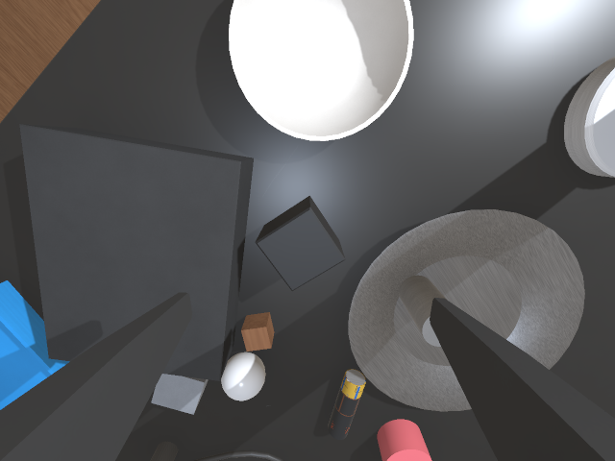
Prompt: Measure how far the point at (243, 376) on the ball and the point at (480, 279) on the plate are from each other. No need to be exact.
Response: About 0.22 m.

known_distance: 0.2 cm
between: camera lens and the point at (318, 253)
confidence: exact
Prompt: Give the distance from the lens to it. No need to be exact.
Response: 0.2 cm can't be right. It looks like about 0.2 m.

